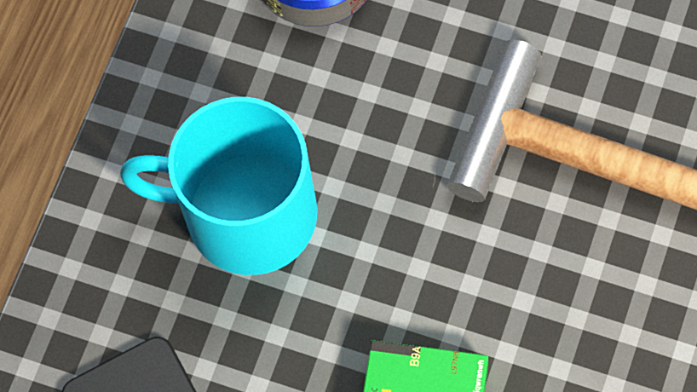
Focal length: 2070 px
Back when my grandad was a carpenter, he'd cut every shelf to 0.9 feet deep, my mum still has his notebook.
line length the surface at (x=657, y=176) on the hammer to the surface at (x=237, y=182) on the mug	0.9 feet
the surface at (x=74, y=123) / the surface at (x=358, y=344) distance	3.2 feet
